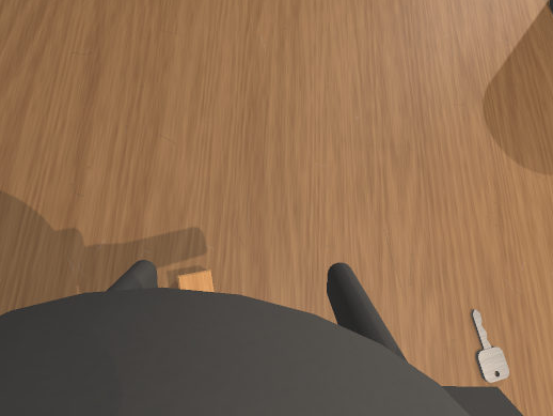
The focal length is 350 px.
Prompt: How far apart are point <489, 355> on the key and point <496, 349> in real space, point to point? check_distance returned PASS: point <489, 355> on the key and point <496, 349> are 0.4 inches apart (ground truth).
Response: 0.4 inches

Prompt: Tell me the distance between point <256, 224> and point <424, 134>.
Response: 8.2 inches

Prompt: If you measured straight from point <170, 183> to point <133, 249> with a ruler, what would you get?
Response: 2.5 inches

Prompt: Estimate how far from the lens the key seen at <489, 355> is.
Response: 12.6 inches

